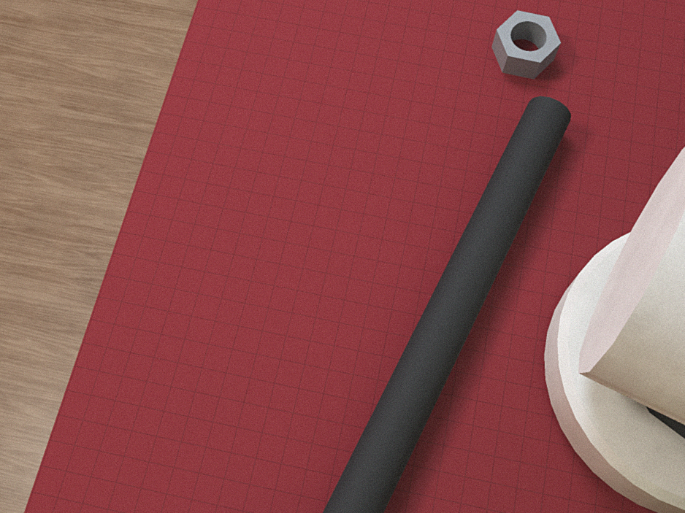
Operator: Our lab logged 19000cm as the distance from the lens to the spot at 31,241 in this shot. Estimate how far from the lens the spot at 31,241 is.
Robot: That 19000cm doesn't fit this picture. I'd estimate 120.5cm.
